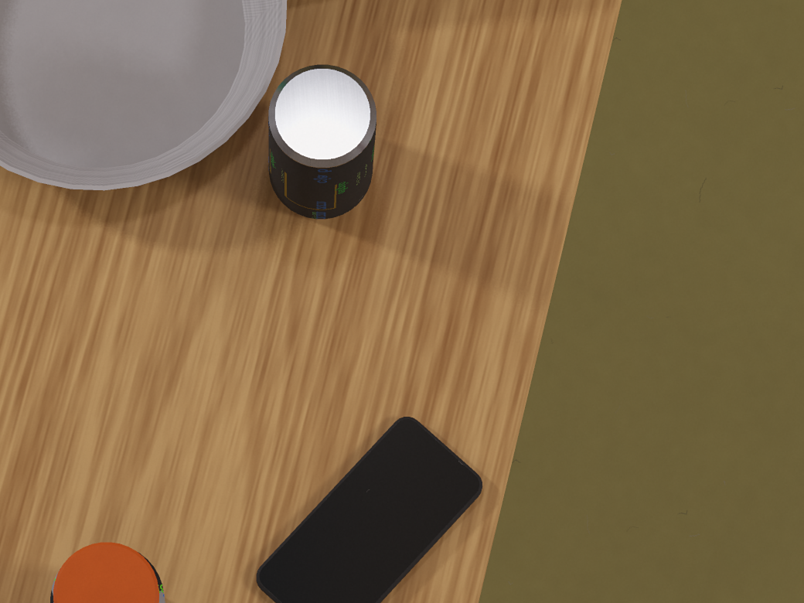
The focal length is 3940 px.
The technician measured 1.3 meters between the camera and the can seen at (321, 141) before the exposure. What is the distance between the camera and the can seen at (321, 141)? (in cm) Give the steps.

Distance ≈ 130.0 cm (your figure)
There's nothing to calculate: the depth is 130.0 cm.
